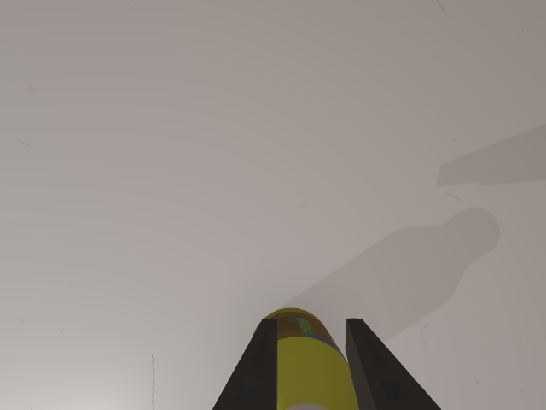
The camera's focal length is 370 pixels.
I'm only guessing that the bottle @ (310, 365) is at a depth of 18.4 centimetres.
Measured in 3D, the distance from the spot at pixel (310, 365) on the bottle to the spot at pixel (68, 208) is 20.4 centimetres.
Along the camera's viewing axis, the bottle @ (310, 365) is 14.7 centimetres out.
